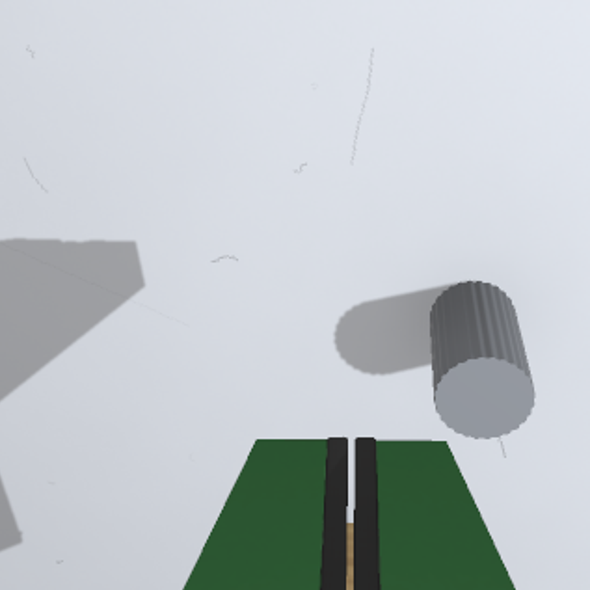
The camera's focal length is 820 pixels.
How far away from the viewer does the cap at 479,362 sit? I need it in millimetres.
138 mm
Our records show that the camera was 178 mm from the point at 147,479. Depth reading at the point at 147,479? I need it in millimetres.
178 mm
